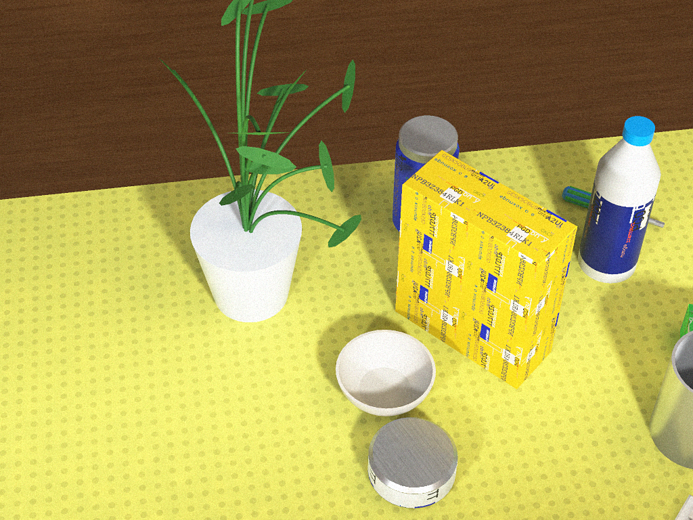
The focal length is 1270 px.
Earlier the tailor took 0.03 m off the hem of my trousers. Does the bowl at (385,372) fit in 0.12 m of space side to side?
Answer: Yes.
